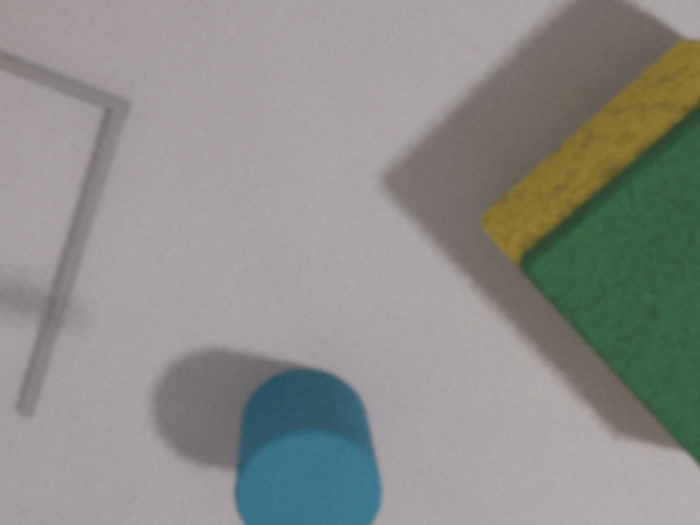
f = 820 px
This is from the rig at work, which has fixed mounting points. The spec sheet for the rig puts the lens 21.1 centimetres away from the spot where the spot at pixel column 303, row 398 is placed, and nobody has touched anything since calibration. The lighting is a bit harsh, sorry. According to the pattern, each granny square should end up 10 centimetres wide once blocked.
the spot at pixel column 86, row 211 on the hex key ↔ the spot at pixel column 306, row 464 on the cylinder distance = 8.6 centimetres
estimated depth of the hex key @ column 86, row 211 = 20.8 centimetres
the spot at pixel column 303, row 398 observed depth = 21.1 centimetres
